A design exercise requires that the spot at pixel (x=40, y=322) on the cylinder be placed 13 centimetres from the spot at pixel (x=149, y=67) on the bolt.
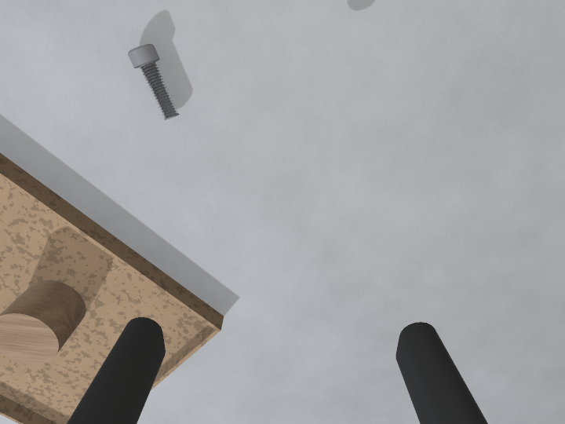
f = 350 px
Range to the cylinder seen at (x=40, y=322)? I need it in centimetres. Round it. 19
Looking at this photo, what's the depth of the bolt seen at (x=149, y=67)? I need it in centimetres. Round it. 16
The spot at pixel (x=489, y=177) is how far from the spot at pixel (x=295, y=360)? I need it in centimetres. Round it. 17
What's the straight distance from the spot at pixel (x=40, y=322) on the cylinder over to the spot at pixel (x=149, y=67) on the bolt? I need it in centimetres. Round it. 14
